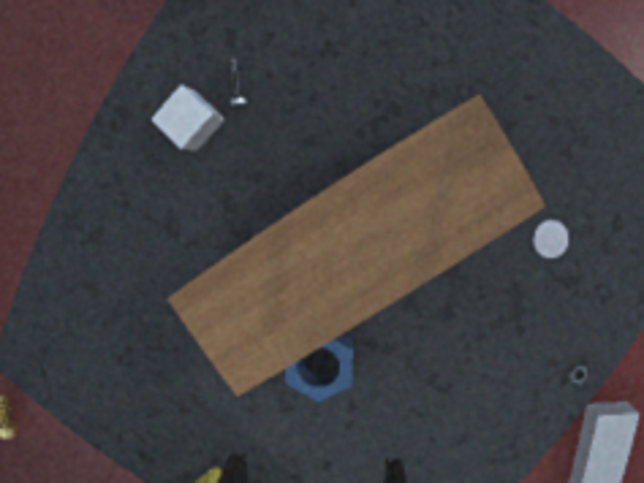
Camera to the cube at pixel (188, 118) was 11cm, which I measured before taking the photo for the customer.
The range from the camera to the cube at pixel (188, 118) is 11cm.
